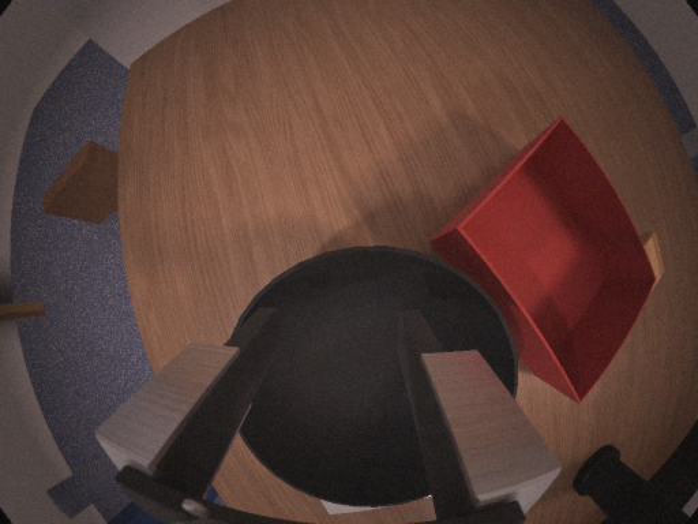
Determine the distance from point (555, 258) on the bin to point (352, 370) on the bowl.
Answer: Around 225 mm, point to point.
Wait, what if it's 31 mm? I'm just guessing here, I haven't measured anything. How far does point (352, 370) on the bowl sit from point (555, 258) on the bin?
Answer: Just about 225 mm.
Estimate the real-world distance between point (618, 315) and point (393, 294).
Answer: Somewhere around 224 mm.
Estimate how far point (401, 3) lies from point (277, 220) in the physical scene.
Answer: I get 342 mm.
